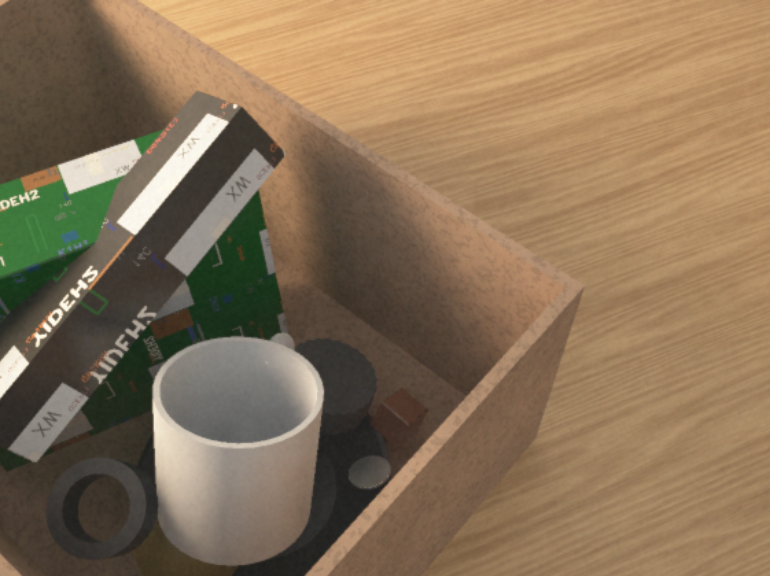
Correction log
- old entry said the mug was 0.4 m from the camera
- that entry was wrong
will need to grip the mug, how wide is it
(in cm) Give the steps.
Distance from the camera ≈ 40.1 cm
Opposite edges: (156, 453), (316, 447)
Size in pixels = sqrt((316 - 156)^2 + (453 - 447)^2) = 160 px
Focal length ≈ 870 px
Actual size = distance from the camera * size in pixels / focal length = 40.1 * 160 / 870 = 7.4 cm
